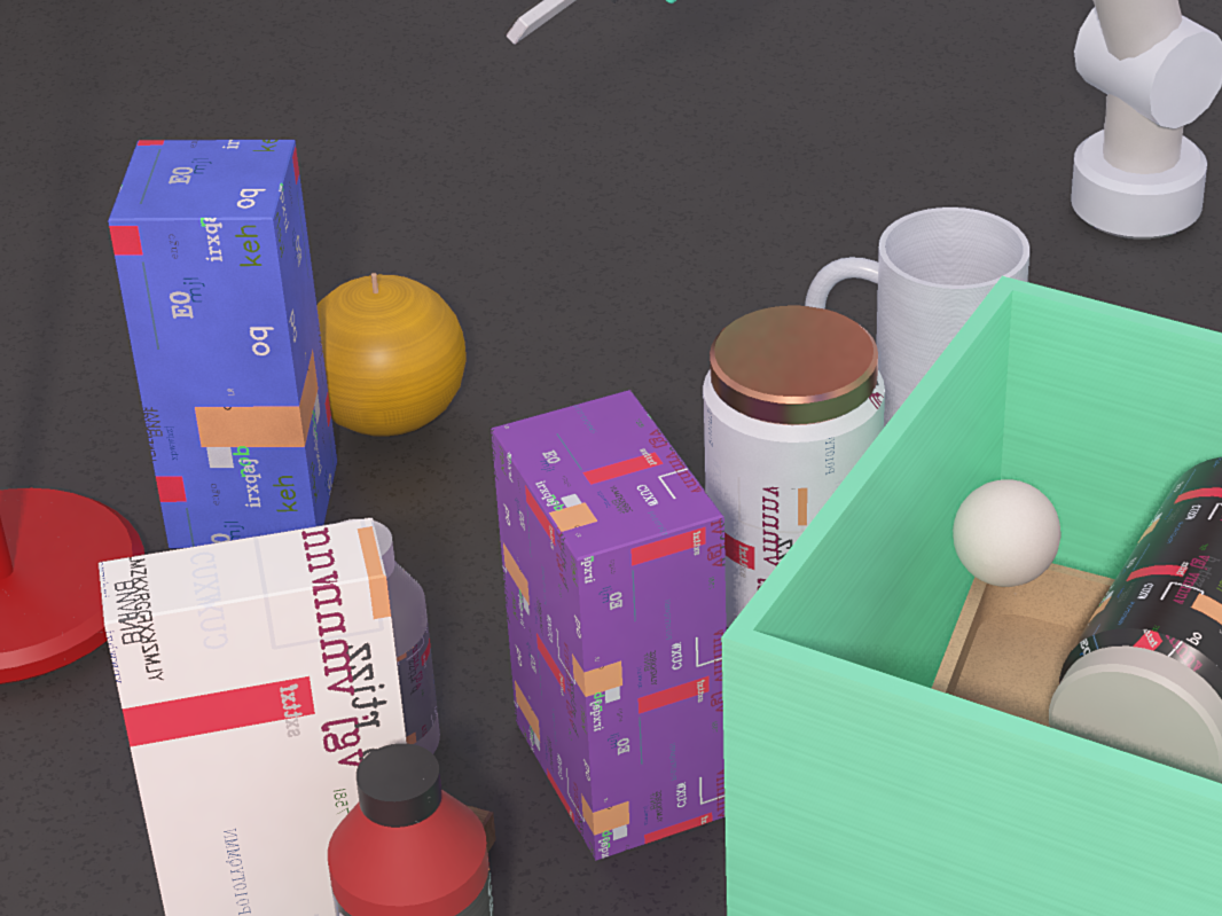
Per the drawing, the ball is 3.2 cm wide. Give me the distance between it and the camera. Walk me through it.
Actual span = 3.2 cm (from the question)
Edge pixels: (953, 533), (1059, 533)
Span in the image = 1059 - 953 = 106 px
Focal length ~ 2600 px
Distance from the camera = focal length * actual span / span in the image = 2600 * 3.2 / 106 = 78.5 cm
